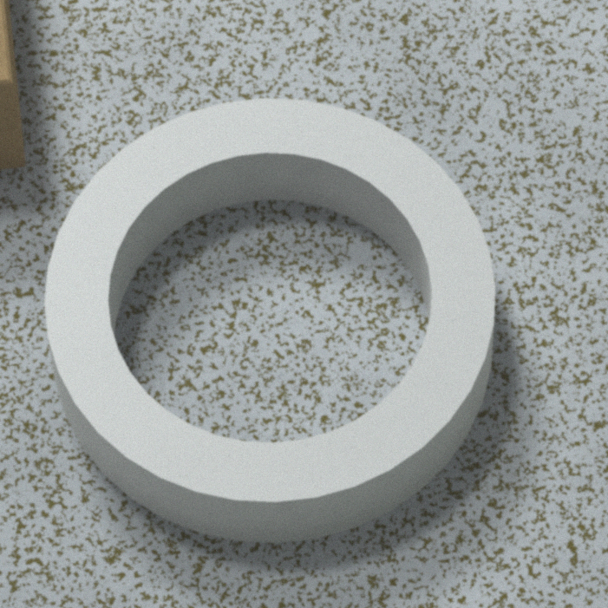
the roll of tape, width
roughly 10.5 cm

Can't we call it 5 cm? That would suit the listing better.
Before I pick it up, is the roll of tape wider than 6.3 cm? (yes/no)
yes

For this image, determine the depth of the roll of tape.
roughly 98.5 cm

